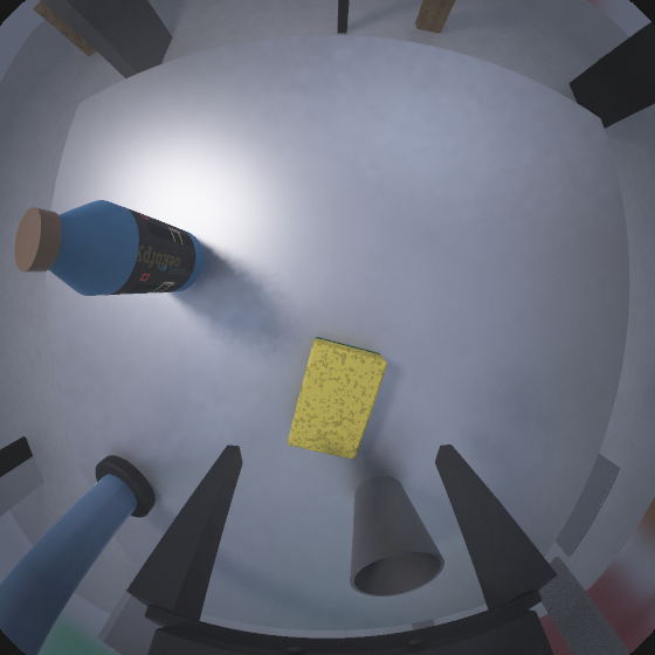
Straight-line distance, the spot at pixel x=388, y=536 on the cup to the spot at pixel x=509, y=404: 0.179m.
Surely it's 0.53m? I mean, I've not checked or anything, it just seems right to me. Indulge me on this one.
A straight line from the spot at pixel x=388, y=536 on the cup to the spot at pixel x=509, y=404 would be 0.179m long.
